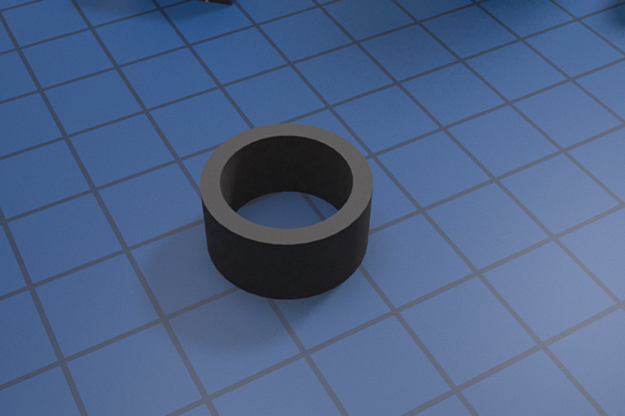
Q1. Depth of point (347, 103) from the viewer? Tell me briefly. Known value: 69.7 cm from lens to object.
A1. It's 69.7 cm away.

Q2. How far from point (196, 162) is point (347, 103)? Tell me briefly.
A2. Straight line: 13.9 cm.

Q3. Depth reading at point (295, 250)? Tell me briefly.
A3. 51.9 cm from the camera.

